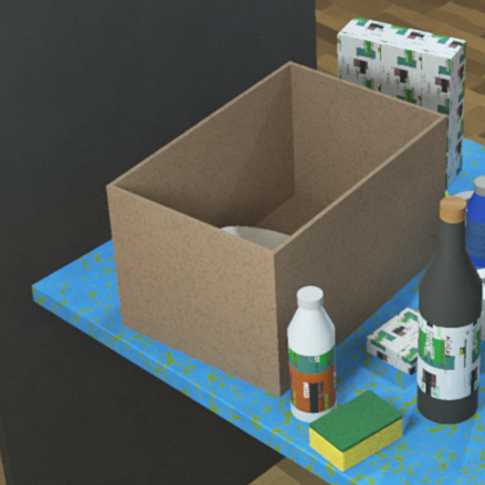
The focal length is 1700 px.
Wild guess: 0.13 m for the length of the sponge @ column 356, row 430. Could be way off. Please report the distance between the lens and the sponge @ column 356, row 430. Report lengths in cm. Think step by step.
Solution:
Real size: about 10.4 cm
Endpoints: (318, 452), (392, 408)
Apparent size = sqrt((392 - 318)^2 + (452 - 408)^2) = 86 px
Depth = focal length * real size / apparent size = 1700 * 10.4 / 86 = 205.6 cm
